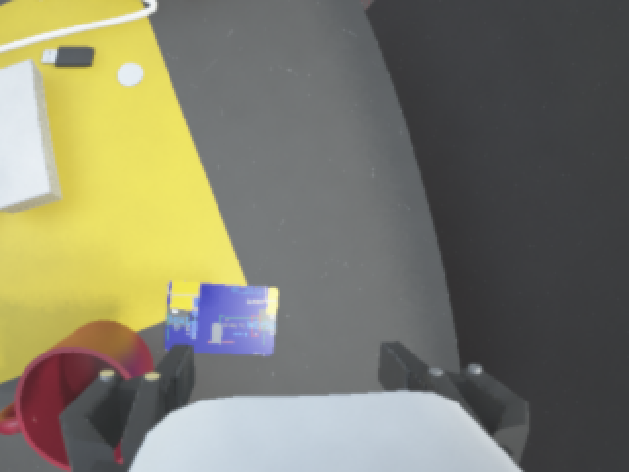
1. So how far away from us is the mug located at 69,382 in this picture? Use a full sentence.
The distance from the camera to the mug located at 69,382 is 10.2 in.
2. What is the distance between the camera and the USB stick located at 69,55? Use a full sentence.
In camera coordinates, the USB stick located at 69,55 has a depth of 10.7 in.
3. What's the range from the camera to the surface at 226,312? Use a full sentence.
The surface at 226,312 has a depth from the camera of 12.2 in.
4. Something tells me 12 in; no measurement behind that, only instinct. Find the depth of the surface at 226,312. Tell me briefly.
The surface at 226,312 sits 12.2 in from the camera.
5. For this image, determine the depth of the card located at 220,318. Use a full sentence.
In camera coordinates, the card located at 220,318 has a depth of 12.1 in.
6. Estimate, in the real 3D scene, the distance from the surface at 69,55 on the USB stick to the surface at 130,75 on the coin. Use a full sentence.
The segment joining the surface at 69,55 on the USB stick and the surface at 130,75 on the coin has a length of 2.2 in.
